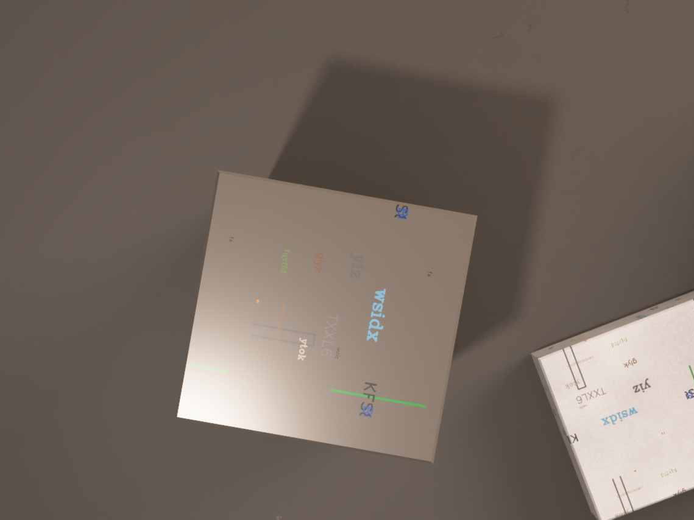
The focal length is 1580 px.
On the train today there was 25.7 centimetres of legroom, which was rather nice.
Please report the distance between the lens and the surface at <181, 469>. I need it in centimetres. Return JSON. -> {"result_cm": 64.6}
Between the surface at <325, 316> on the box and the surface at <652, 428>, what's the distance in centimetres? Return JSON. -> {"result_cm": 22.8}
